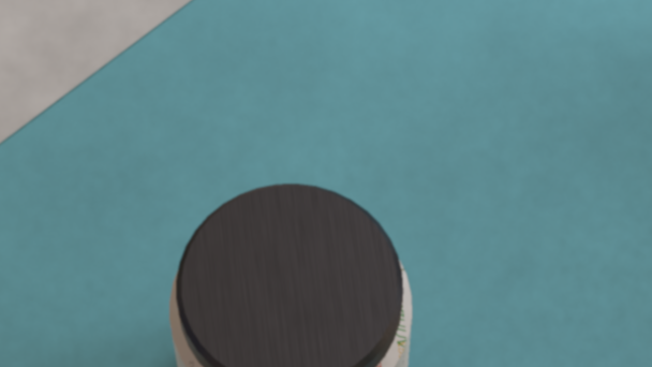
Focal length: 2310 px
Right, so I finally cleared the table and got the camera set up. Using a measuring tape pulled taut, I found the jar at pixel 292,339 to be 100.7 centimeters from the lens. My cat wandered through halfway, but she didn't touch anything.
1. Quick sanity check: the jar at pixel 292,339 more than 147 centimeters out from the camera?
No.
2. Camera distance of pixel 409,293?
104.4 centimeters.
